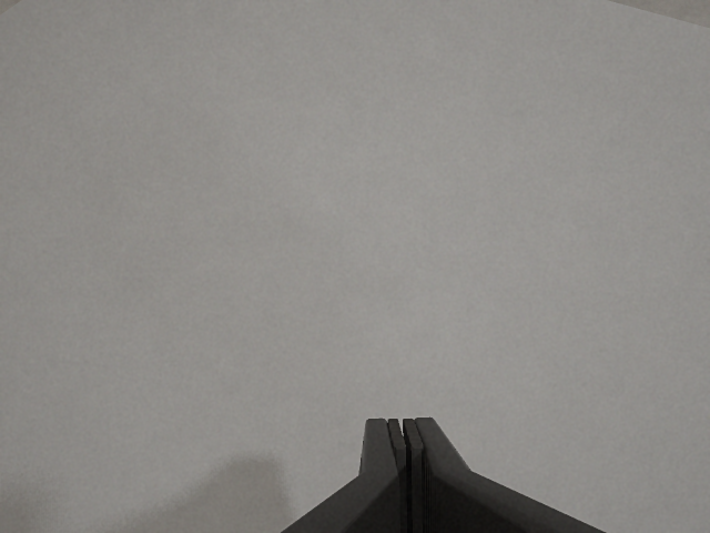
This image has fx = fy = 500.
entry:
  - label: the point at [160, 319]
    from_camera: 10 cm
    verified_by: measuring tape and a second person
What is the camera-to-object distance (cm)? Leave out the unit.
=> 10
